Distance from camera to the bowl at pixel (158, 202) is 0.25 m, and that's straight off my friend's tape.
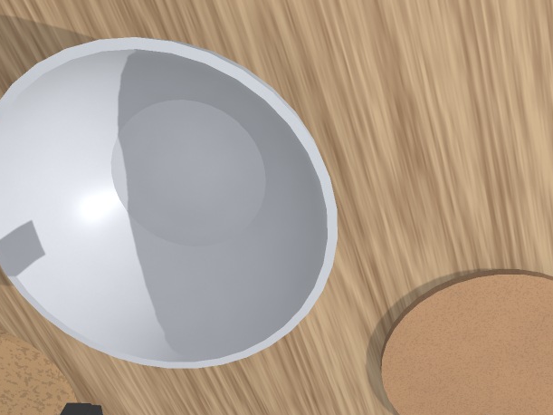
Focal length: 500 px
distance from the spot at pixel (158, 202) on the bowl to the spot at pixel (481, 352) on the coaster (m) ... 0.19
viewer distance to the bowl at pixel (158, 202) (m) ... 0.25
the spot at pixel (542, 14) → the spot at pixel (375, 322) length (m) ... 0.17
